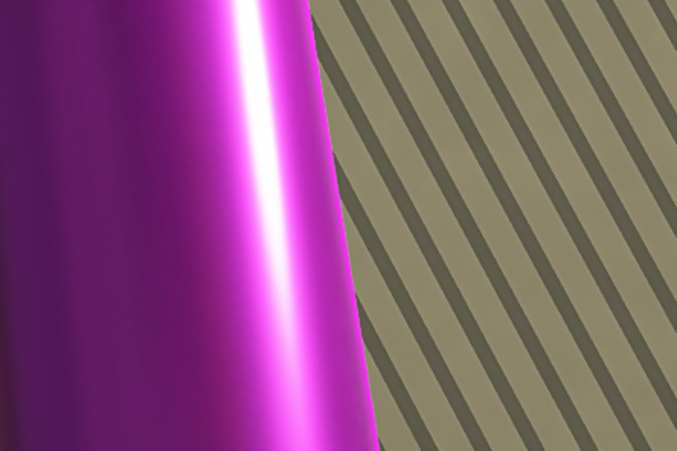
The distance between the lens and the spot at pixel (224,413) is 41.6 cm.
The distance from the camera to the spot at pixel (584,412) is 174.9 cm.
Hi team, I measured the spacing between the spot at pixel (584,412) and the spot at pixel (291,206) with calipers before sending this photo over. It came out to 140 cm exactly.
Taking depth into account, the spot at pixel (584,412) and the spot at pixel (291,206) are 140 cm apart.
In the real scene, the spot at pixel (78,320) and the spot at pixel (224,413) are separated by 2.5 cm, point to point.
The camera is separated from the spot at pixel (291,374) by 44.8 cm.
